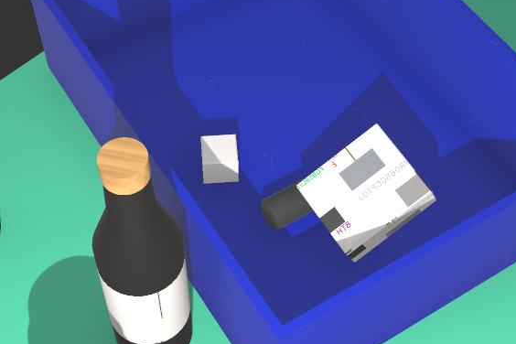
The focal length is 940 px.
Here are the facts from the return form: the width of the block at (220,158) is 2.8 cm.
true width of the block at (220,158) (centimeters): 2.8
